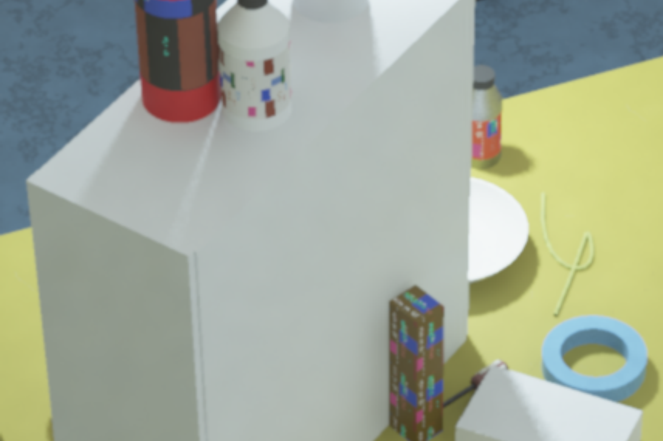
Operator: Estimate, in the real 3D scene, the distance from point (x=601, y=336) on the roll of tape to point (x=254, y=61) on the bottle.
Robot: approx. 0.71 m
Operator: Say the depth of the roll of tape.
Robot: approx. 3.66 m
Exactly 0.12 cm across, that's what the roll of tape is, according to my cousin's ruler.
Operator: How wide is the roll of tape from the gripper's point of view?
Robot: That 0.12 cm doesn't fit this picture. I'd estimate 0.12 m.
